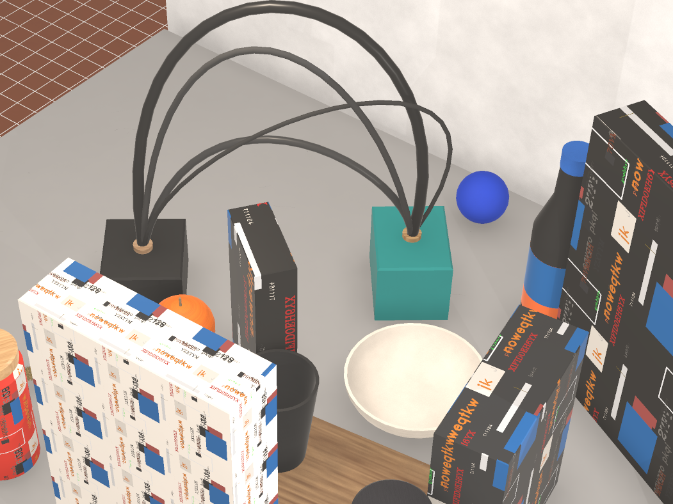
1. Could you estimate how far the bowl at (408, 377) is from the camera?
Approx. 1.343 m.
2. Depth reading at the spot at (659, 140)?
Approx. 1.133 m.
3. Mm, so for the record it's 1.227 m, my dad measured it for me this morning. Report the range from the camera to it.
1.227 m.
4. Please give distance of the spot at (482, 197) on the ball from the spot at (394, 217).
Approx. 0.128 m.
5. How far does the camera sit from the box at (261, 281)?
Approx. 1.279 m.
